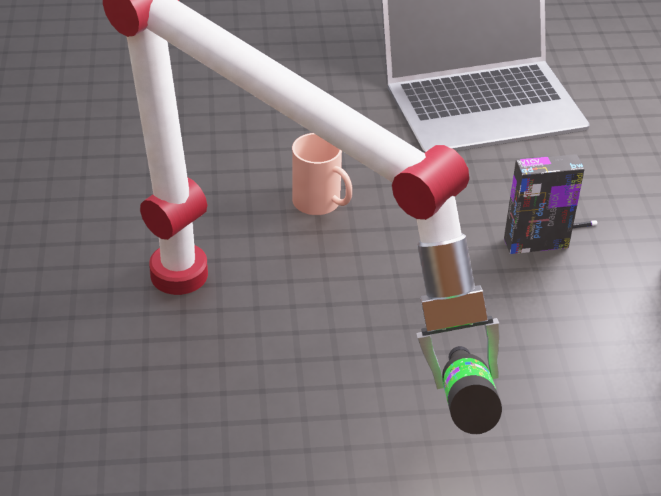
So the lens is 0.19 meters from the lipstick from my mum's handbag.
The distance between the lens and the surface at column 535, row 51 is 2.31 meters.
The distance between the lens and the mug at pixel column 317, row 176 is 1.96 meters.
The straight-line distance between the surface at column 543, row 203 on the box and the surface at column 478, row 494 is 0.49 meters.
